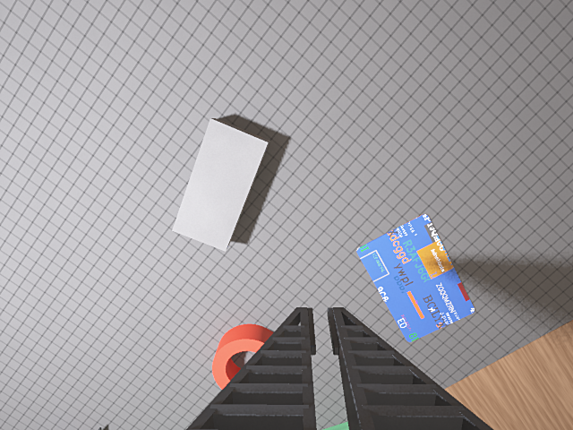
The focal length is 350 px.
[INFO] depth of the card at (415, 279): 251 mm
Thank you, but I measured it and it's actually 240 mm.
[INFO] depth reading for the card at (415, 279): 240 mm
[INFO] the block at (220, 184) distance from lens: 208 mm
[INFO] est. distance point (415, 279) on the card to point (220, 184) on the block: 145 mm
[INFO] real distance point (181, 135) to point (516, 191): 214 mm
